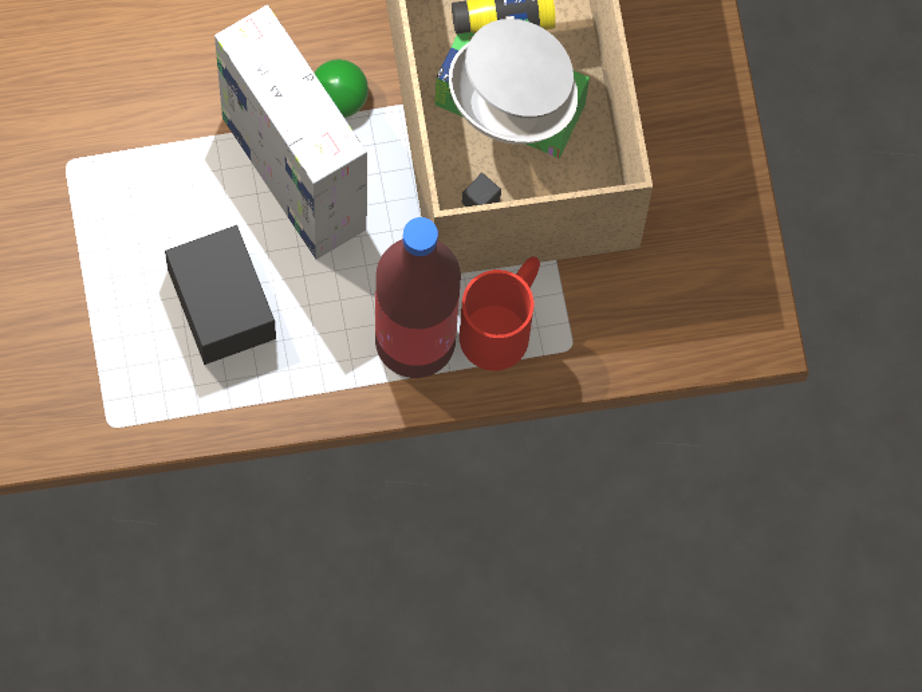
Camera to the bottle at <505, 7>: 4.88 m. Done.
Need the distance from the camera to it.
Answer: 4.88 m
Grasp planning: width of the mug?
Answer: approx. 0.09 m
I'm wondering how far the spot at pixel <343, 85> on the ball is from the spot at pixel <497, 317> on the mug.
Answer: approx. 0.36 m
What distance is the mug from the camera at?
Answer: approx. 4.91 m
